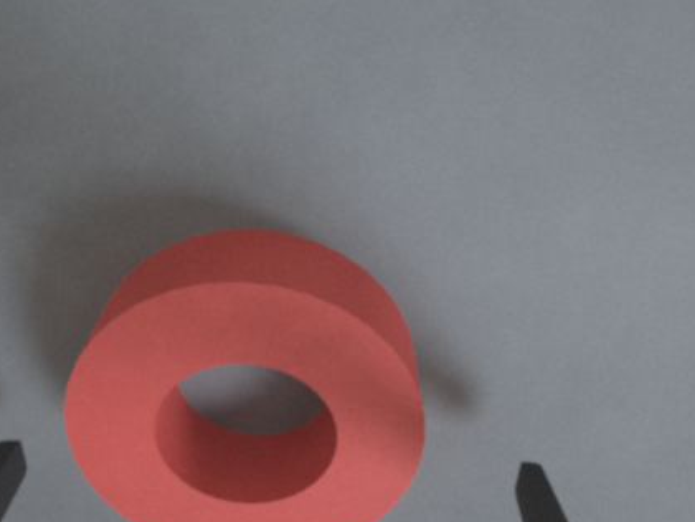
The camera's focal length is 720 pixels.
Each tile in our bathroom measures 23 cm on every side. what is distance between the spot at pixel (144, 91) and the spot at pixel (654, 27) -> About 7.9 cm
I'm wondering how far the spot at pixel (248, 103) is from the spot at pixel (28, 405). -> About 7.8 cm
